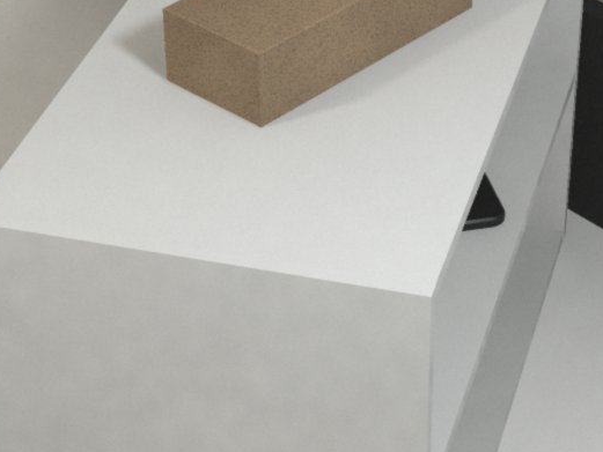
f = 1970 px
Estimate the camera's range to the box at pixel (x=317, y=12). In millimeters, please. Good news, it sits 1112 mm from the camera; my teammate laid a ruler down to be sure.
1112 mm.
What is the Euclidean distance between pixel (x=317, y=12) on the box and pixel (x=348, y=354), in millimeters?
213 mm.
